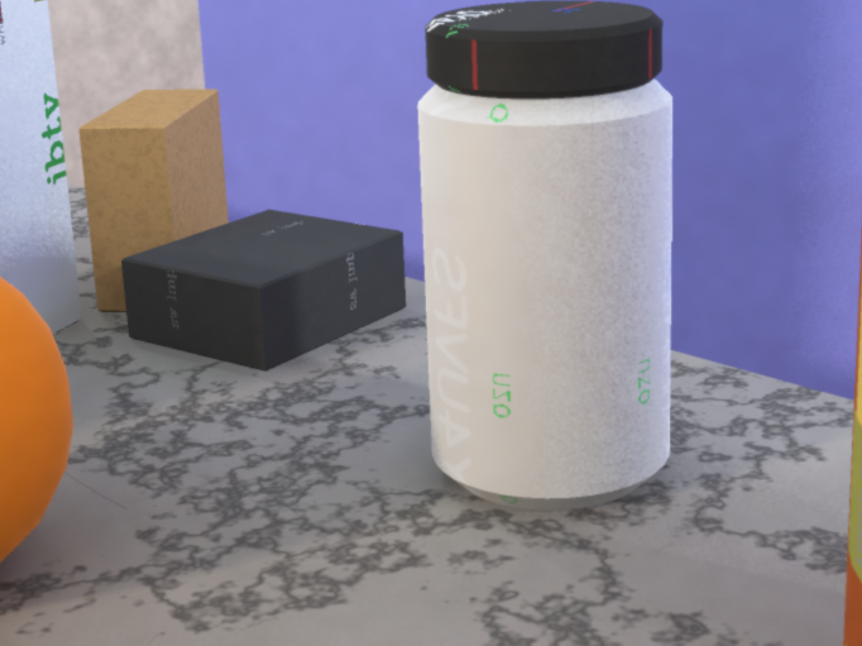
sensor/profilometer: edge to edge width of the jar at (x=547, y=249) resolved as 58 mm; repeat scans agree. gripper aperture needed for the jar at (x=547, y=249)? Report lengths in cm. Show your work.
Actual size = 5.8 cm, as given
So the width is 5.8 cm.
